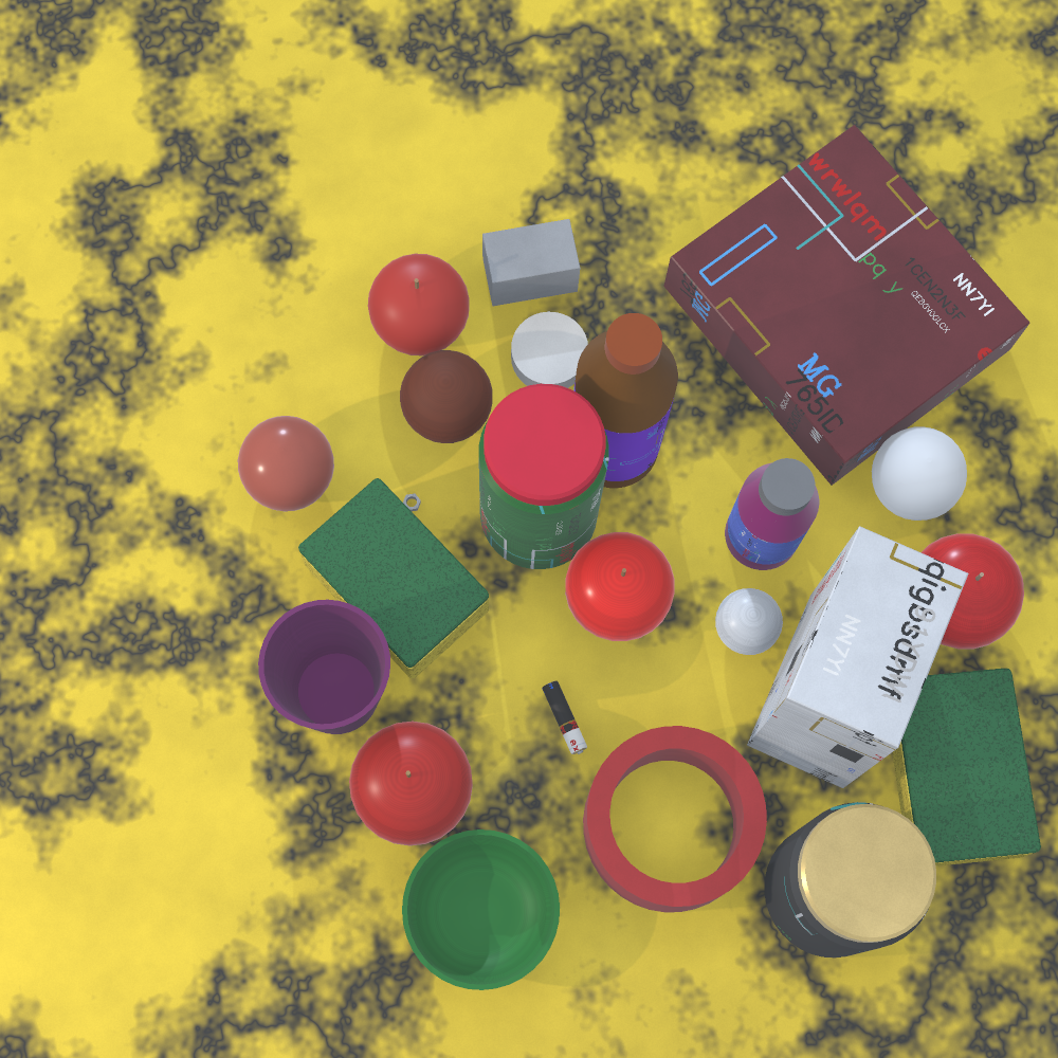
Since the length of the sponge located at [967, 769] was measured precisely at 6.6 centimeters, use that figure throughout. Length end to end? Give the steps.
Real size: about 6.6 cm (as stated)
There's nothing to calculate: the length is 6.6 cm.
